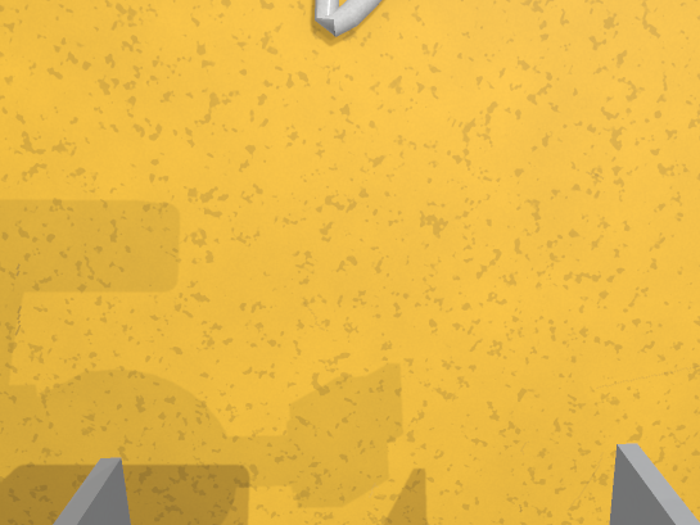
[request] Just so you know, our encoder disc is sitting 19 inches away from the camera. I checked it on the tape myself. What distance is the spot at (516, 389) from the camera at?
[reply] 7.9 inches
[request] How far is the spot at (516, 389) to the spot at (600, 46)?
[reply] 4.1 inches
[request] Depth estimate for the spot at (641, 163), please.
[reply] 7.3 inches
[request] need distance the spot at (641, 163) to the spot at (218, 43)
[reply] 5 inches
